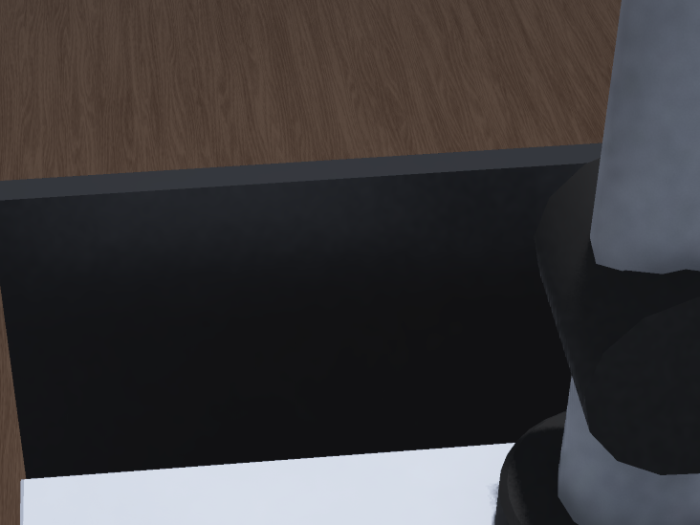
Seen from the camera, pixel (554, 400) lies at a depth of 1.12 metres.
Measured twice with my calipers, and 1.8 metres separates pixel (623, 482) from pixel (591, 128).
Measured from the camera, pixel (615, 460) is 0.826 metres away.
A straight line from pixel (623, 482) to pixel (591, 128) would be 1.8 metres long.
